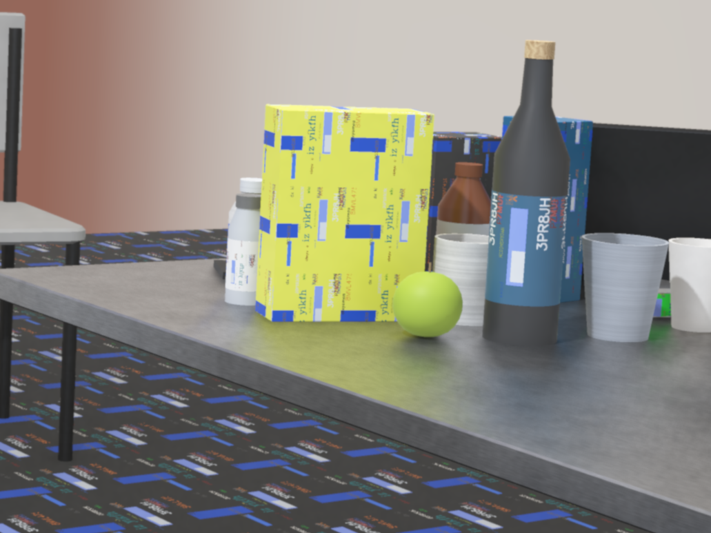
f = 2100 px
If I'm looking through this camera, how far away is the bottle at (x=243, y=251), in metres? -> 2.23 meters
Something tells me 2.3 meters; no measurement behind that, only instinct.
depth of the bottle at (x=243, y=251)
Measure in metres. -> 2.23 meters
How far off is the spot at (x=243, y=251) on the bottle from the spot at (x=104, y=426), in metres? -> 2.25 meters
